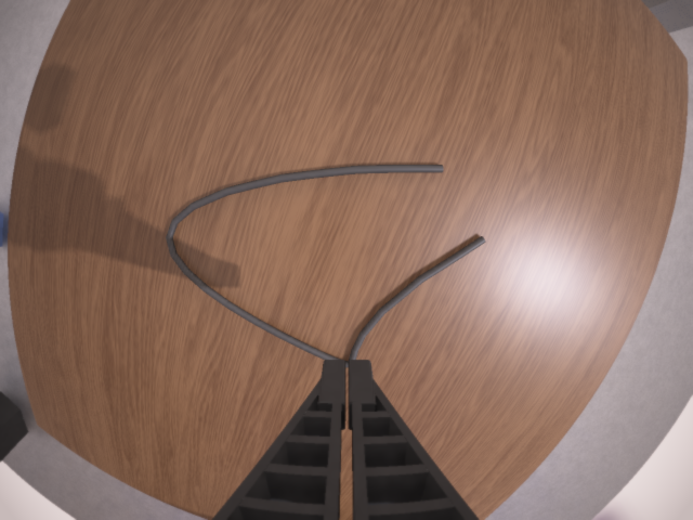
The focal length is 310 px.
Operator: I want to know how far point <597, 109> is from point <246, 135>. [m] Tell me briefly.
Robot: Close to 0.259m.
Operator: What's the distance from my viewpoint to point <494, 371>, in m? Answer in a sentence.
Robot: It's about 0.209m away.
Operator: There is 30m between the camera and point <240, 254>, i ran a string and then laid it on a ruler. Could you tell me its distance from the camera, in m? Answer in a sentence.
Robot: About 0.179m, going by the photo. Is 30m a typo?
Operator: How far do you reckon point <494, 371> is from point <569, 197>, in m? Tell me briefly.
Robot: 0.143m
